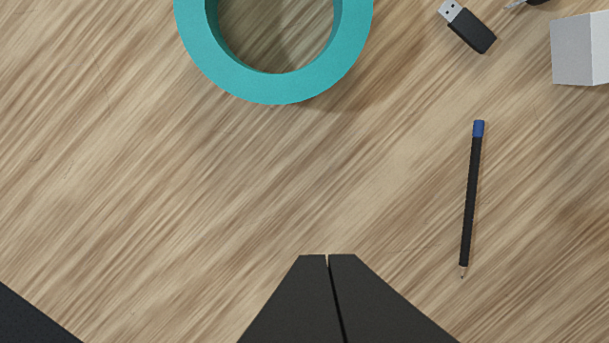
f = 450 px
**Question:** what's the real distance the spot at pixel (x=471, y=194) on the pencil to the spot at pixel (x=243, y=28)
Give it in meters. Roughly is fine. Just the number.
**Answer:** 0.2

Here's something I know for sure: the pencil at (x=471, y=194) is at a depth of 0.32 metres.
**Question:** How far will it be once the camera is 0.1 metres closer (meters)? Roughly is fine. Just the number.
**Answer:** 0.22

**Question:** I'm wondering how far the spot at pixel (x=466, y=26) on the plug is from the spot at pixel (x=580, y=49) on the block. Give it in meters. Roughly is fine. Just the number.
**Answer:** 0.07

